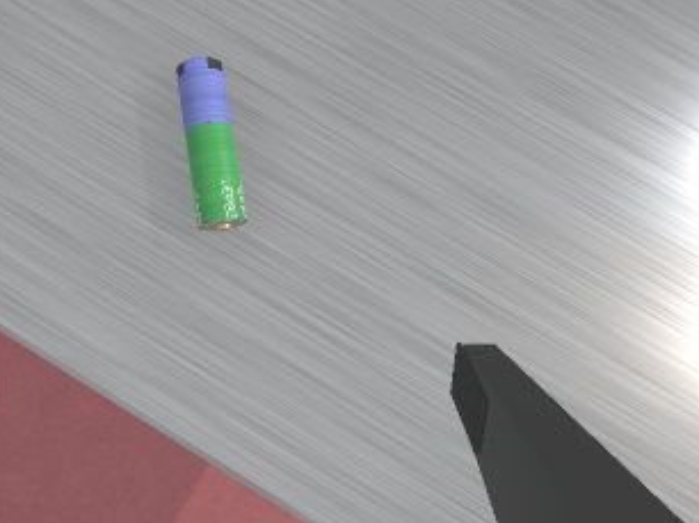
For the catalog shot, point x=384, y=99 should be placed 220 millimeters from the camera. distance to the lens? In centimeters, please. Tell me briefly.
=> 19.8 centimetres.
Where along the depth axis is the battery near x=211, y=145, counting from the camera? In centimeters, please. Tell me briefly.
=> Approximately 17.1 centimetres.
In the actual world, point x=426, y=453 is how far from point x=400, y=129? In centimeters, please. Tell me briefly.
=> 9.6 centimetres
